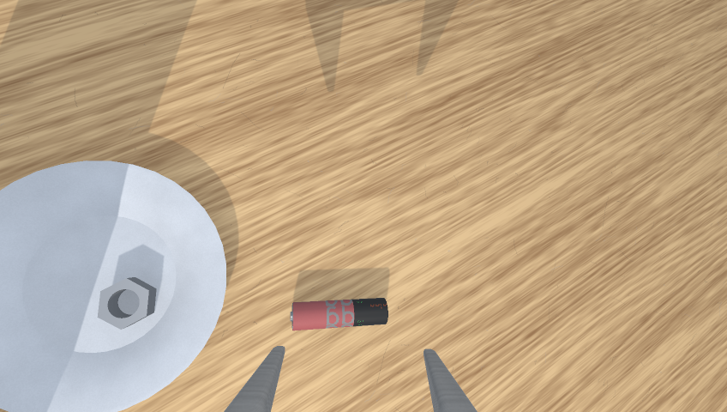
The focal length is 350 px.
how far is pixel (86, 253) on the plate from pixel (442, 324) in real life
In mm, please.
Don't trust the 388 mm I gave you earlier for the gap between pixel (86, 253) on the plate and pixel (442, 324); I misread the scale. In the real scene, pixel (86, 253) on the plate and pixel (442, 324) are separated by 247 mm, point to point.
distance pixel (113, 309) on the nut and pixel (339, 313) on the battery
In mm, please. The straight-line distance between pixel (113, 309) on the nut and pixel (339, 313) on the battery is 137 mm.
